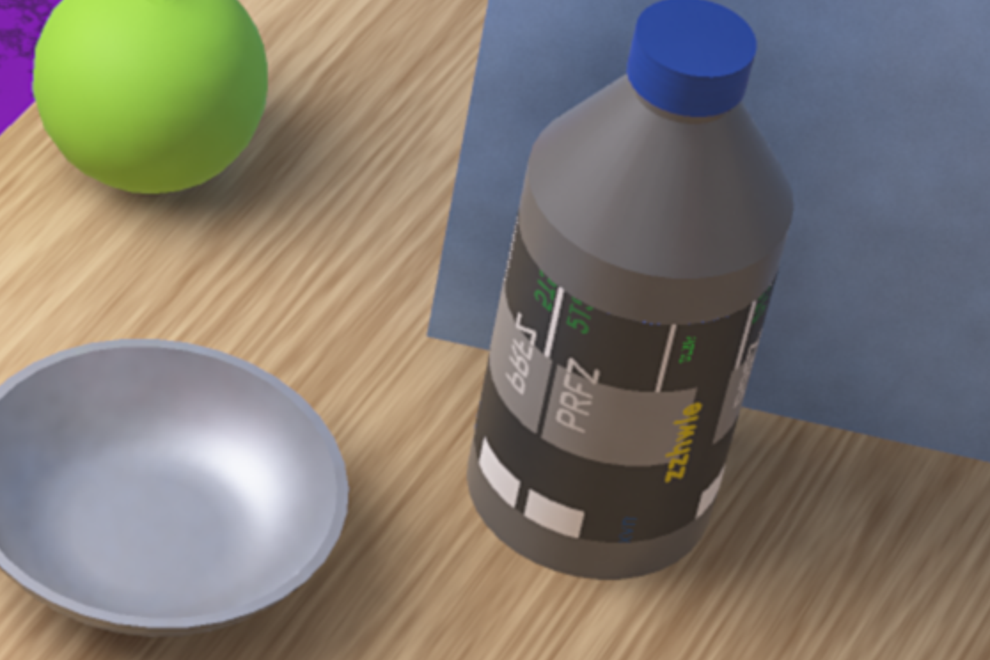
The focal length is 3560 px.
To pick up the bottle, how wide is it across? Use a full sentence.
The span of the bottle from edge to edge is 66mm.
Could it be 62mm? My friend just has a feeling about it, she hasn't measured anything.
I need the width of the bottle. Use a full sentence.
Edge to edge, the bottle spans 66mm.
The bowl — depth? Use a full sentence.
The camera depth at the bowl is 955mm.
